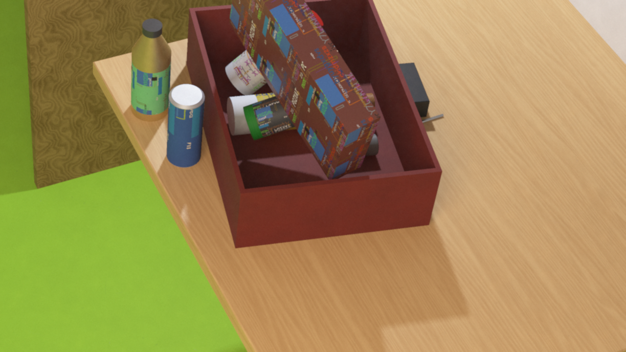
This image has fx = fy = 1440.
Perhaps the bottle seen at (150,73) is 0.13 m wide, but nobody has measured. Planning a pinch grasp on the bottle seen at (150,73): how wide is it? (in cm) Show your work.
Depth: about 220.3 cm
Endpoints: (131, 69), (170, 70)
Apparent size = sqrt((170 - 131)^2 + (70 - 69)^2) = 39 px
Actual size = depth * apparent size / focal length = 220.3 * 39 / 1440 = 6.0 cm
